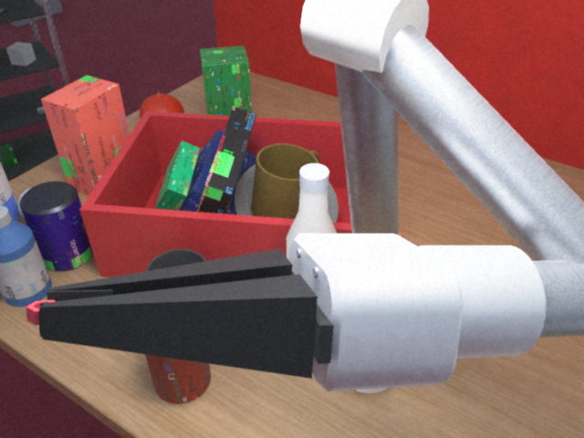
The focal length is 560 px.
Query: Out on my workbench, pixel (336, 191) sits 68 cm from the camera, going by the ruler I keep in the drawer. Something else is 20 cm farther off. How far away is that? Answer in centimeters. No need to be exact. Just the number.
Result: 88
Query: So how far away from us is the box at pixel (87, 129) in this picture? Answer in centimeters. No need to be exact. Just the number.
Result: 62
